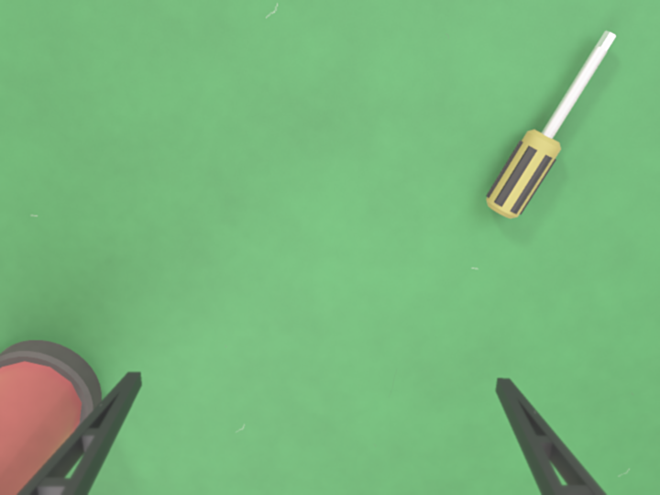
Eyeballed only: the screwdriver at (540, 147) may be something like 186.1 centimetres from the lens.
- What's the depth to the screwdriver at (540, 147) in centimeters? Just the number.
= 36.6
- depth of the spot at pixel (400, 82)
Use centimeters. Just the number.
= 37.8
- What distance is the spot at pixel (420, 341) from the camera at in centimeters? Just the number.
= 44.5
